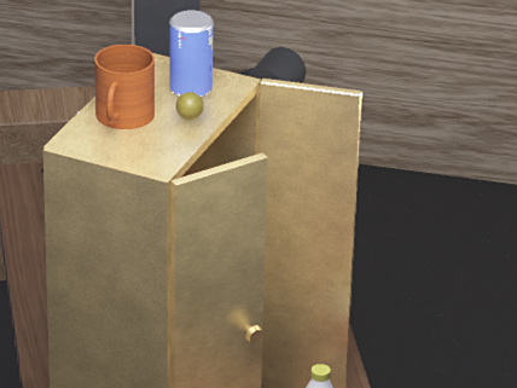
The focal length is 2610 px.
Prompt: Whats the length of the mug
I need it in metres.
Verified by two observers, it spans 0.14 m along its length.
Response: 0.14

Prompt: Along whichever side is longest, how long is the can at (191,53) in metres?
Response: 0.13

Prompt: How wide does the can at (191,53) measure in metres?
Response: 0.07

